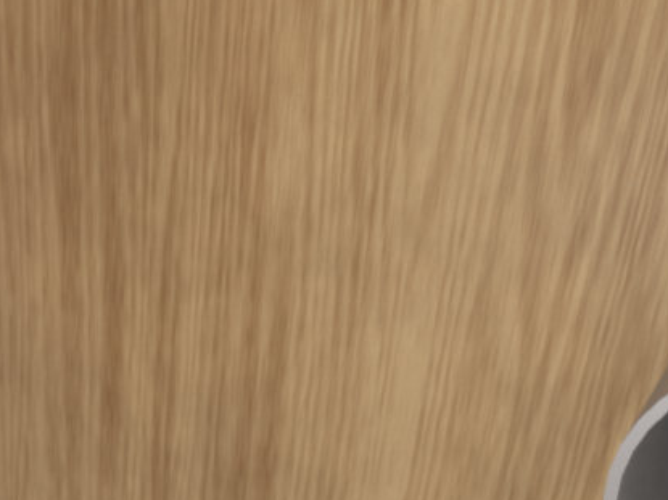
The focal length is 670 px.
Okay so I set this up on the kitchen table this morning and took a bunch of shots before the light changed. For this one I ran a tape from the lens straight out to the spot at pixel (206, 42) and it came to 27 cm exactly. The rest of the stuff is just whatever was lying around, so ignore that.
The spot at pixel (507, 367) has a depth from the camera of 24 cm.
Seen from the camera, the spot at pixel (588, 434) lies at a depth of 23 cm.
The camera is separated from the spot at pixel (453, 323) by 24 cm.
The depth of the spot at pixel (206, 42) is 27 cm.
